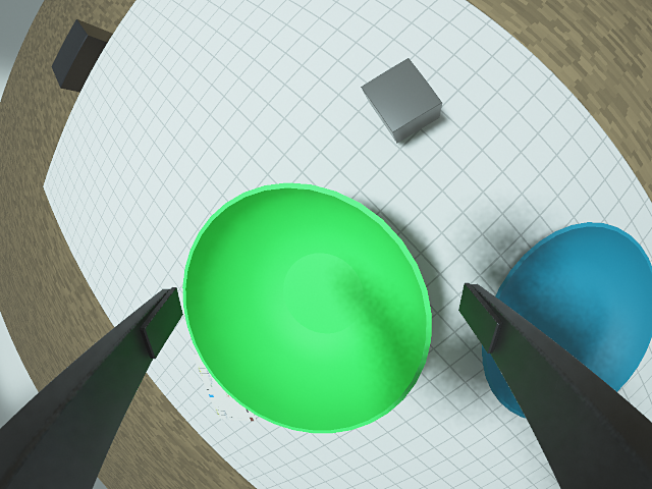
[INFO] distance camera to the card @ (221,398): 0.31 meters
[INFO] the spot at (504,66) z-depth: 0.19 meters
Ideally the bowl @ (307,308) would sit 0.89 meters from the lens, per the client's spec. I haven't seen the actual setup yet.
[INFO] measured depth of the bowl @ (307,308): 0.26 meters
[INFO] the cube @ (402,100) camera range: 0.18 meters
